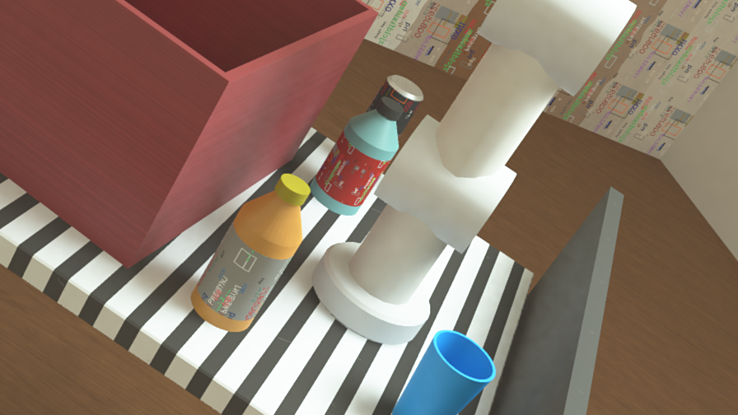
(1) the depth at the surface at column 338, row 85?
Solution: Around 3.961m
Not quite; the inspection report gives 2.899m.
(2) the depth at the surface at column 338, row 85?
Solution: 2.899m
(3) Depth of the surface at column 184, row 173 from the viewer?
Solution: Around 0.77m
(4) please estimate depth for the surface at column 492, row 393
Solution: Around 0.916m
